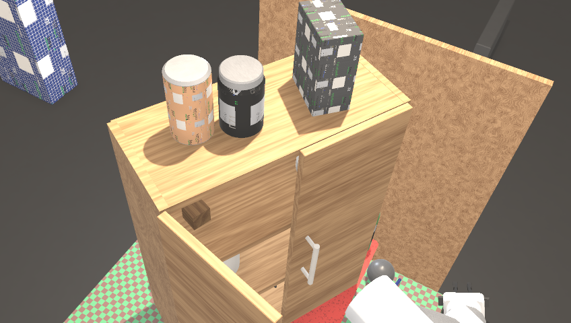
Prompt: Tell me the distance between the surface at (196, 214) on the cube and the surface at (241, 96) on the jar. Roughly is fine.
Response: Measured in 3D, the distance from the surface at (196, 214) on the cube to the surface at (241, 96) on the jar is 0.26 m.

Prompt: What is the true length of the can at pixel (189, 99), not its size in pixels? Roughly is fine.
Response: The overall length of the can at pixel (189, 99) works out to 0.13 m.

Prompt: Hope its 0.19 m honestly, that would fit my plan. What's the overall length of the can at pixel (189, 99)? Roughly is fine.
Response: The overall length of the can at pixel (189, 99) works out to 0.13 m.

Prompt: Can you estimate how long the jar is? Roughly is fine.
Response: The longest visible dimension of the jar is 0.12 m.

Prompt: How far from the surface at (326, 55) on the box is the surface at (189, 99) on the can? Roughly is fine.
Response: As the crow flies, the surface at (189, 99) on the can to the surface at (326, 55) on the box is 0.2 m.

